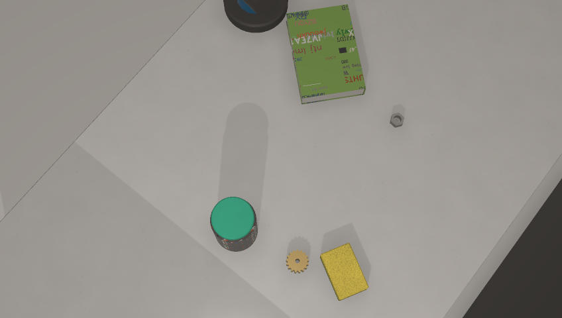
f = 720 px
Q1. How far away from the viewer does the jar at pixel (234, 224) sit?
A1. The camera is 1.3 m from the jar at pixel (234, 224).

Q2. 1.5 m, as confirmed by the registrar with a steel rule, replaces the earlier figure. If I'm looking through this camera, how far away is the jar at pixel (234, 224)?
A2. I'll go with the given 1.5 m.

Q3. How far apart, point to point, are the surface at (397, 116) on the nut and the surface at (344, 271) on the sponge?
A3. I get 0.4 m.

